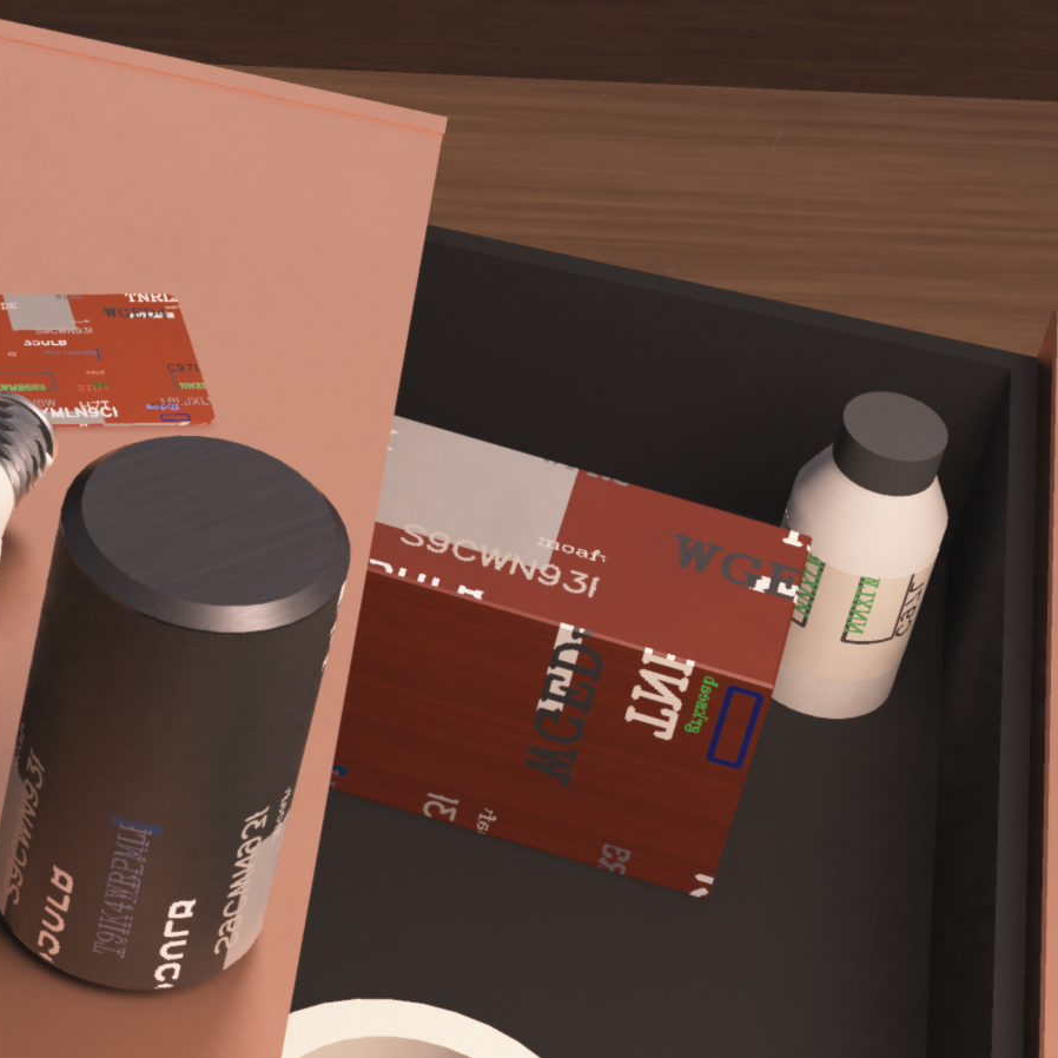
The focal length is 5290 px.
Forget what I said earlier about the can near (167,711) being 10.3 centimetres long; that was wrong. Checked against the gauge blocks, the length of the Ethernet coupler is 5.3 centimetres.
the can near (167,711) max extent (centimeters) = 13.3
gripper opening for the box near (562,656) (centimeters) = 11.2
